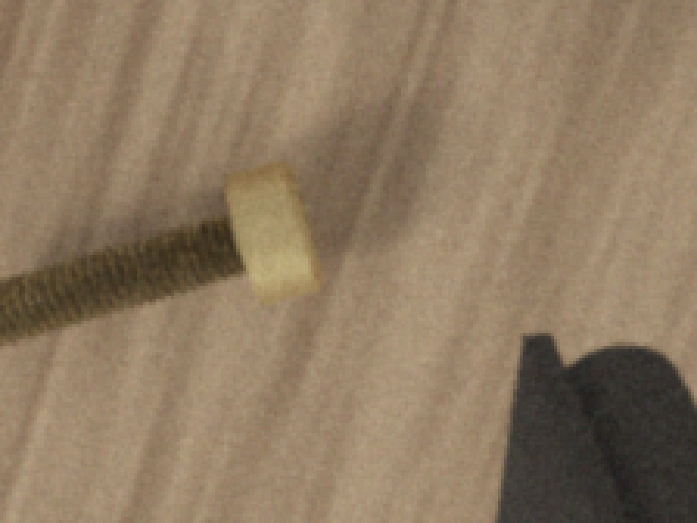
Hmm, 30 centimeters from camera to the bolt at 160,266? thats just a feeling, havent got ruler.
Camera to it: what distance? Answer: 14.8 centimeters
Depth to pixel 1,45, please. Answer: 15.6 centimeters
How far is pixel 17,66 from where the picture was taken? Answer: 15.6 centimeters
